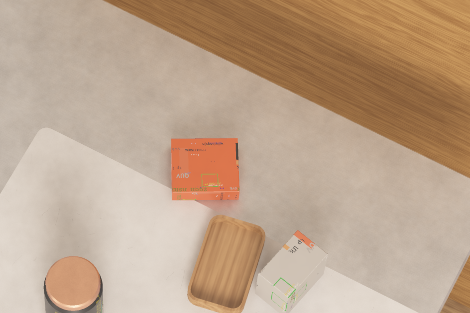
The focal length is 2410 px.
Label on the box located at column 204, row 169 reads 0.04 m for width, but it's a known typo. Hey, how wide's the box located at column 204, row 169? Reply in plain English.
Looks like 0.09 m.
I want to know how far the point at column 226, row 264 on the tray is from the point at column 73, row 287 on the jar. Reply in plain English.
My estimate is 0.25 m.
